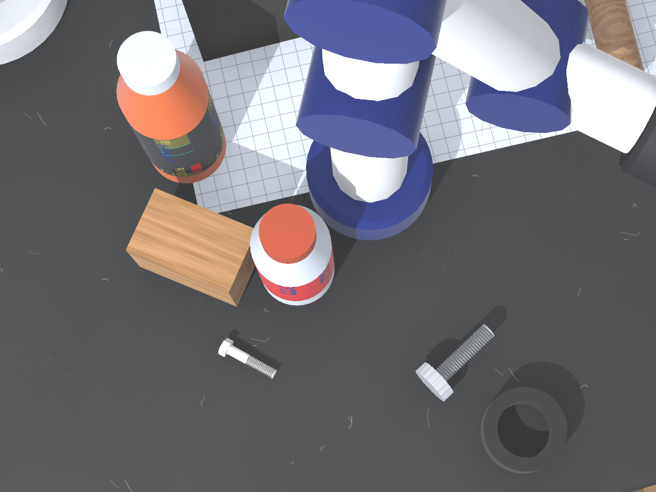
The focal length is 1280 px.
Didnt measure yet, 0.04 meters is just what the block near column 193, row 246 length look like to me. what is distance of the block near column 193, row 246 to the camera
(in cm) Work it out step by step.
Physical size ≈ 7.3 cm
Edge pixels: (138, 223), (253, 270)
Size in pixels = √((253 − 138)² + (270 − 223)²) = 124 px
Distance from the camera = focal length × physical size / size in pixels = 1280 × 7.3 / 124 = 75.4 cm
